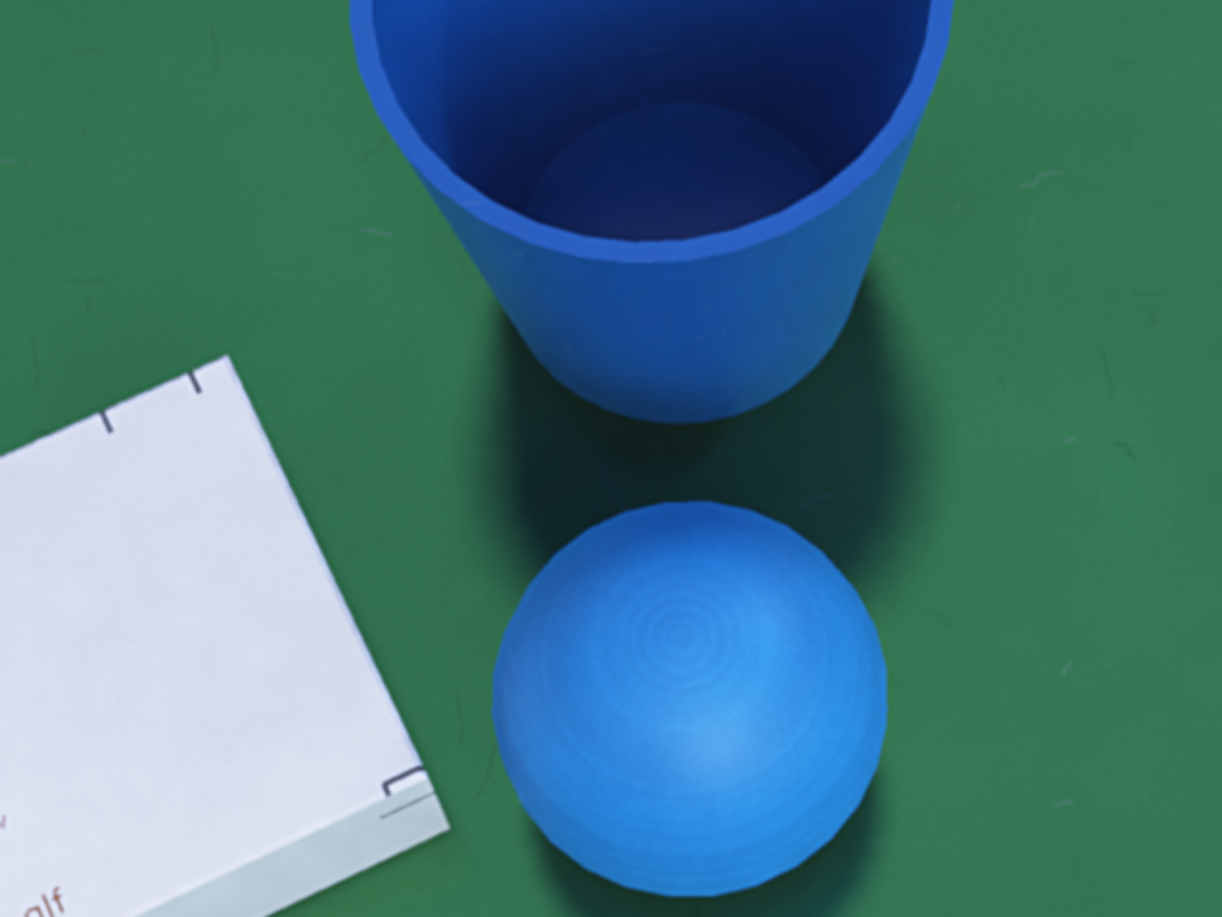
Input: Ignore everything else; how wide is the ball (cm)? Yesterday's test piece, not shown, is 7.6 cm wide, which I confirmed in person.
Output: 5.5 cm
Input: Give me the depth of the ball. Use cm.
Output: 44.9 cm
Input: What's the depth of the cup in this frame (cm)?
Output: 53.5 cm
